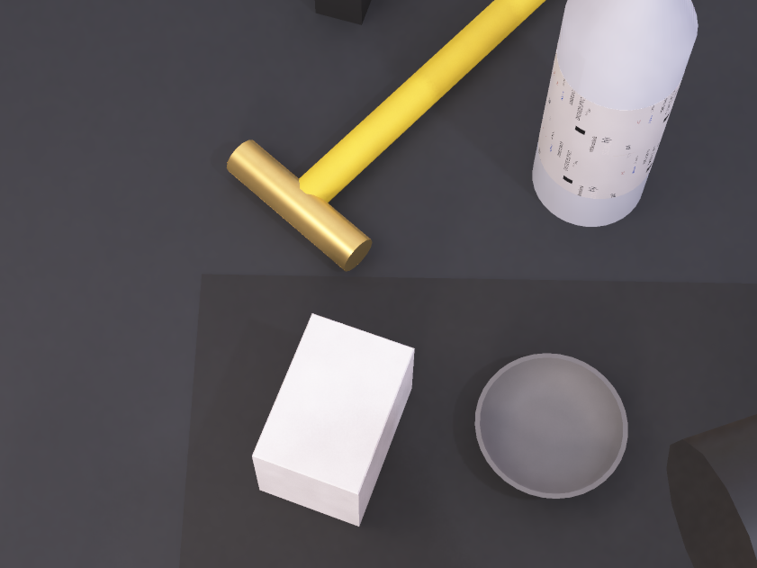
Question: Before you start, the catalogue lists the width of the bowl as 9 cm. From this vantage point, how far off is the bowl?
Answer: The camera is 90 cm from the bowl.

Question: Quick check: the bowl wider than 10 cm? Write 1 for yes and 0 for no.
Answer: 0

